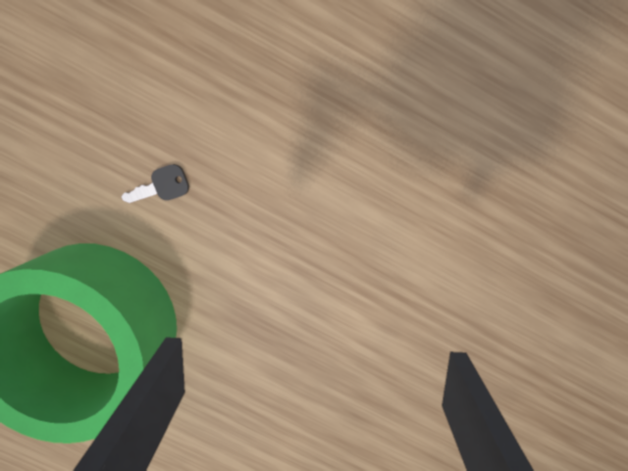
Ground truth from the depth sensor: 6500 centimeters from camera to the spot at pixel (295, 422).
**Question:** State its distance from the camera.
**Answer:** It looks closer to 27.6 centimeters, so I'd double-check that 6500 centimeters.

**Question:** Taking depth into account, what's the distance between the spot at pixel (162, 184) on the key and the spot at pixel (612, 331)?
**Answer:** 28 centimeters

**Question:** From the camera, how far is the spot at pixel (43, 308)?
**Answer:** 26.3 centimeters

